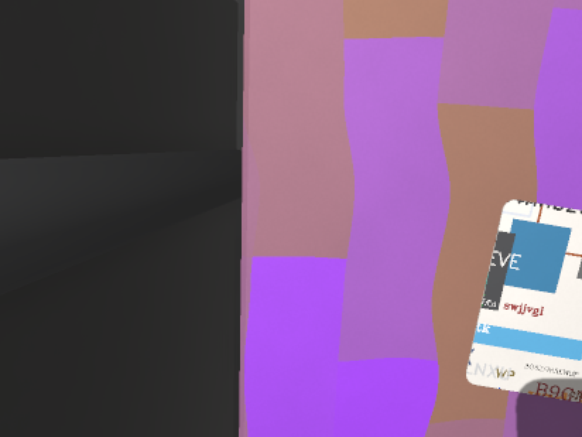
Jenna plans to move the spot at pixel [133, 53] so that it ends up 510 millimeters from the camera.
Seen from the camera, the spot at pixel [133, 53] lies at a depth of 576 millimeters.
